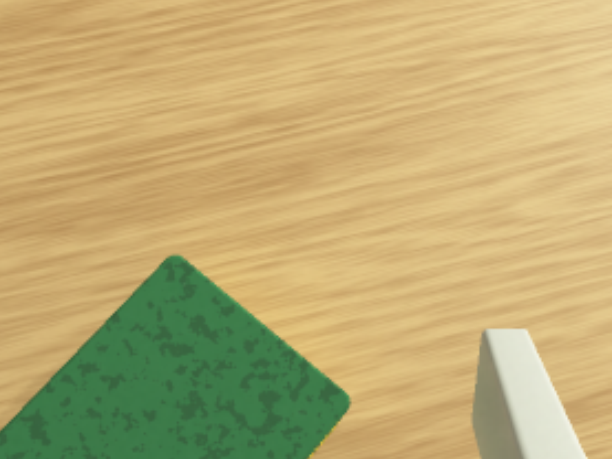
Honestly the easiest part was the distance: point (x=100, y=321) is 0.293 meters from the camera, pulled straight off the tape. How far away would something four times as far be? 1.172 meters
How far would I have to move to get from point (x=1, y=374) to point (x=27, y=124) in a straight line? 0.074 meters
